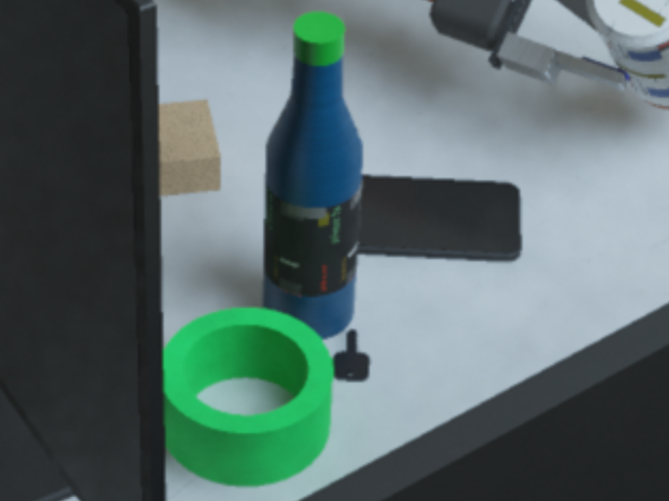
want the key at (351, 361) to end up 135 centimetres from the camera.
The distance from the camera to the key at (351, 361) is 153 centimetres.
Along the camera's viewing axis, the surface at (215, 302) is 157 centimetres out.
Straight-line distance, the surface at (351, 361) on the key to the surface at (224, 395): 8 centimetres.
